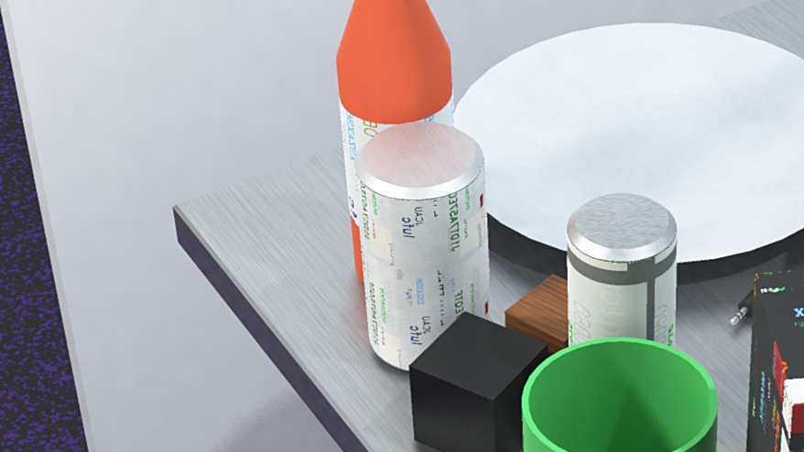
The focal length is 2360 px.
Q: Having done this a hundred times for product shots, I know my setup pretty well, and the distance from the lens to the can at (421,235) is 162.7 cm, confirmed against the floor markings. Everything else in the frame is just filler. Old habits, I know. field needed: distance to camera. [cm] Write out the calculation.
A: Distance from the camera ~ 162.7 cm, as given
There's nothing to calculate: the depth is 162.7 cm.
